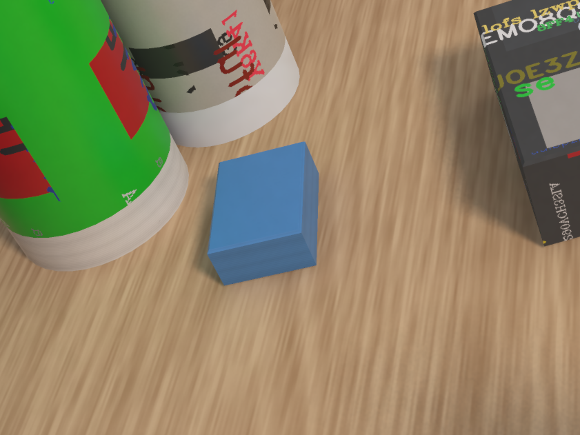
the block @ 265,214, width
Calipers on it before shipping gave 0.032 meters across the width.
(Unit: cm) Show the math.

Real span ~ 3.2 cm (from the question)
There's nothing to calculate: the width is 3.2 cm.
